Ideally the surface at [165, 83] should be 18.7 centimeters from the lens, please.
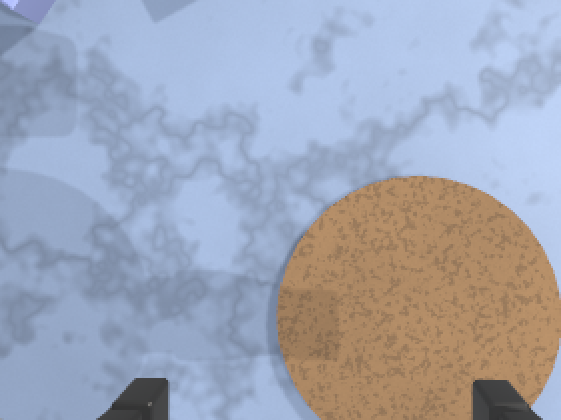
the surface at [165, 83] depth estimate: 23.9 centimeters
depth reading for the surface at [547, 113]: 22.9 centimeters
